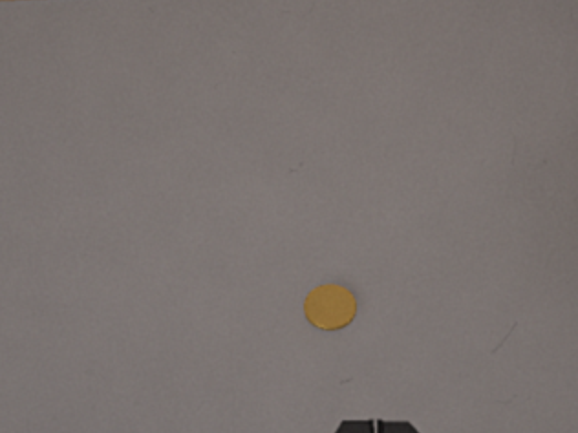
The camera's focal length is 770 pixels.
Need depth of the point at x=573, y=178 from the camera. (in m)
0.32 m
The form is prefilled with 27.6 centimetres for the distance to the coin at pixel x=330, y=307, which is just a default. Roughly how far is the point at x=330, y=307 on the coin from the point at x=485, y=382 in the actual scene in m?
0.06 m
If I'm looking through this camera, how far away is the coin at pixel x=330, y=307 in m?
0.278 m
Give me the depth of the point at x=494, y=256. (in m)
0.294 m
